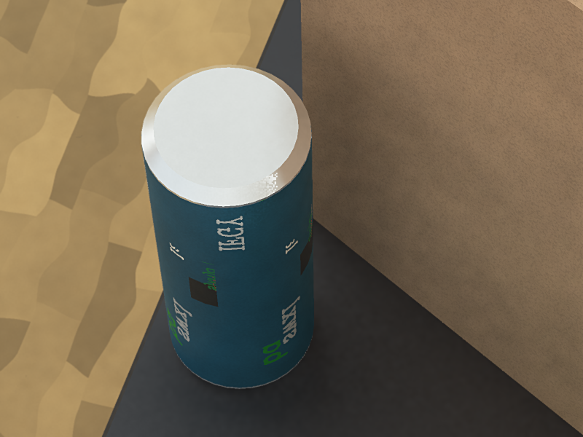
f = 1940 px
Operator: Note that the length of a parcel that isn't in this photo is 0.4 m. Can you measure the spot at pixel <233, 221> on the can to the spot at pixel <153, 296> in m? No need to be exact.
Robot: 0.85
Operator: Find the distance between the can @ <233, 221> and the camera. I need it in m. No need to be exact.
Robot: 0.6
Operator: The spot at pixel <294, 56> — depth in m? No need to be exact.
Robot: 0.78
